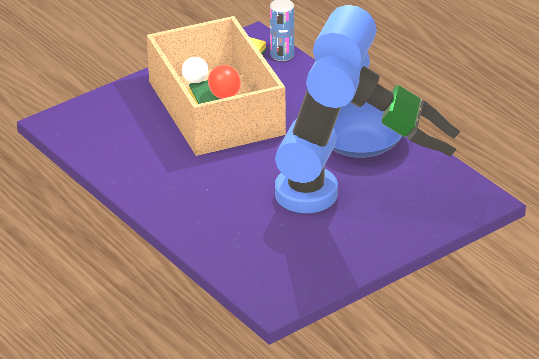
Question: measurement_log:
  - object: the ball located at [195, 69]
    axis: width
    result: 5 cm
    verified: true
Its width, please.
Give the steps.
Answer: Real span = 5.0 cm (given)
Answer: 5.0 cm
